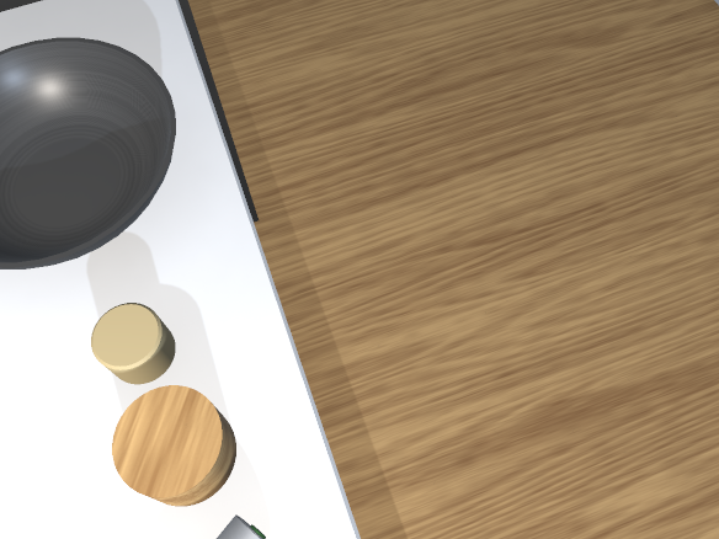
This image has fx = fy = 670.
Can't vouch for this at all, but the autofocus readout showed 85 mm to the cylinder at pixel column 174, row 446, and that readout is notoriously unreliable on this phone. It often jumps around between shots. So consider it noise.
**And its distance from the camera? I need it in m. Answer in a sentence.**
Relative to the camera, the cylinder at pixel column 174, row 446 sits at a depth of 0.308 meters.

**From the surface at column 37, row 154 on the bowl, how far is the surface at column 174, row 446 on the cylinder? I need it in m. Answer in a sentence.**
The vector from the surface at column 37, row 154 on the bowl to the surface at column 174, row 446 on the cylinder has a length of 0.225 meters.

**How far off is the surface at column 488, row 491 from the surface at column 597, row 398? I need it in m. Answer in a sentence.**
As the crow flies, the surface at column 597, row 398 to the surface at column 488, row 491 is 0.22 meters.

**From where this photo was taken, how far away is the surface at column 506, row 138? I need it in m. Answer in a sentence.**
The range from the camera to the surface at column 506, row 138 is 1.221 meters.

